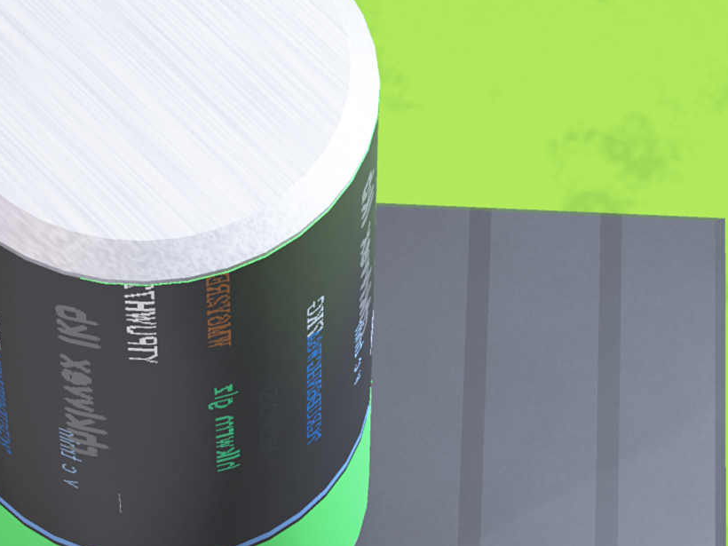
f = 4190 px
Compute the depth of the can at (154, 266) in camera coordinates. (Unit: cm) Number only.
57.4

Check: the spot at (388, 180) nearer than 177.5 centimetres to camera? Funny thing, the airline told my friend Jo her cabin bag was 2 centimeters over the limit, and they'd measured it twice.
yes

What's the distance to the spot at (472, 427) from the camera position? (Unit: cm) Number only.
69.9

